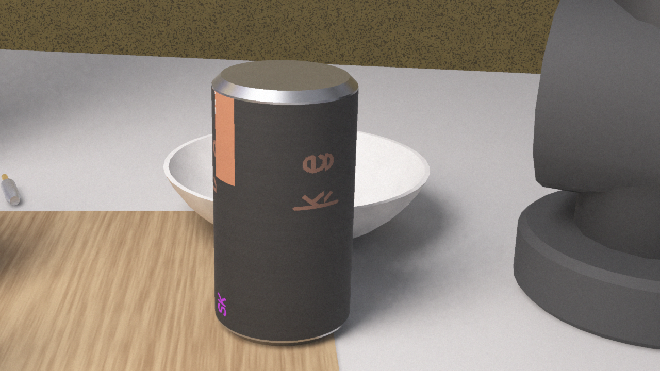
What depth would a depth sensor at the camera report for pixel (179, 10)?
307.1 cm.
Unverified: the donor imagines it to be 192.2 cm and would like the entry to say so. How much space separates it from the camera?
307.1 cm.
